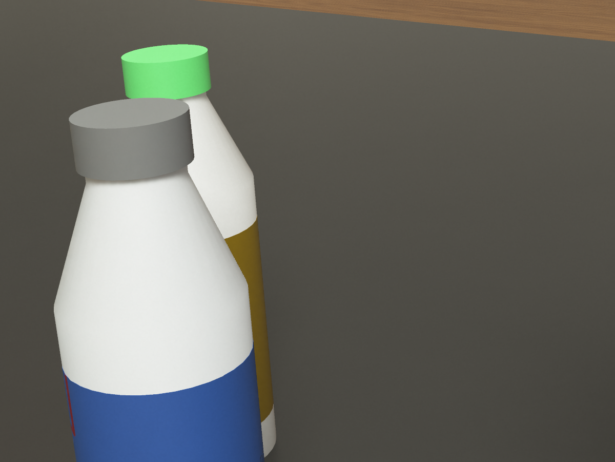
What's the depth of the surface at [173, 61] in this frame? 40.8cm.
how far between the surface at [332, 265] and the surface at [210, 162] 23.1cm.
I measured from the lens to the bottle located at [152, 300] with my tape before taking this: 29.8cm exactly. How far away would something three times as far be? 89.4cm.
